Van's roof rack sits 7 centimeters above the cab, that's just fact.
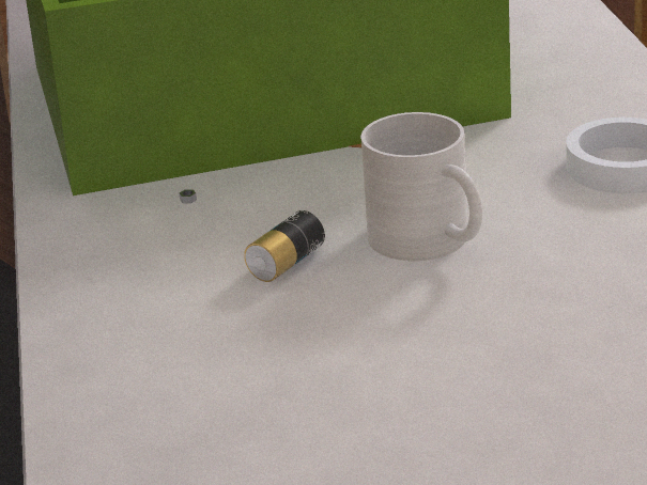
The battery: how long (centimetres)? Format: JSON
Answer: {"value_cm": 7}
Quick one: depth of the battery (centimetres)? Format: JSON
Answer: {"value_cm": 127}
